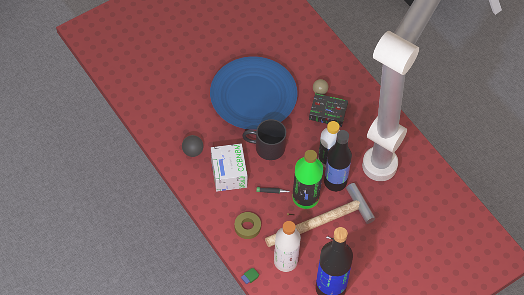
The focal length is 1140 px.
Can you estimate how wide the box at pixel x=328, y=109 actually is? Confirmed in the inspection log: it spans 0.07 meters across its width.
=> 0.07 meters wide.
